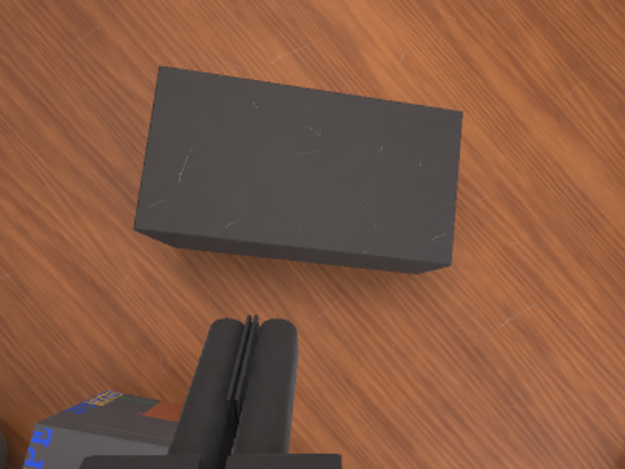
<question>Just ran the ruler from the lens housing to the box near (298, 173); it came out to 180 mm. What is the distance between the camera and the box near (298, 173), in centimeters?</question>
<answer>18 cm</answer>
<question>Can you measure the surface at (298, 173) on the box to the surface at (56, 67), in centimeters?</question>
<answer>14.9 cm</answer>
